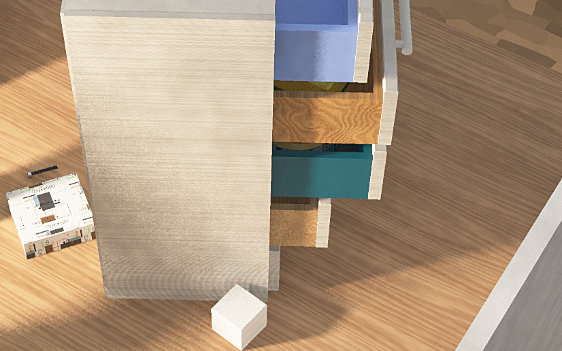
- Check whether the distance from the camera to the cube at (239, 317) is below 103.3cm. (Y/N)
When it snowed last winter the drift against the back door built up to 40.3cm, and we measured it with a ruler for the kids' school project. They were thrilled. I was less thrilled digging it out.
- N.
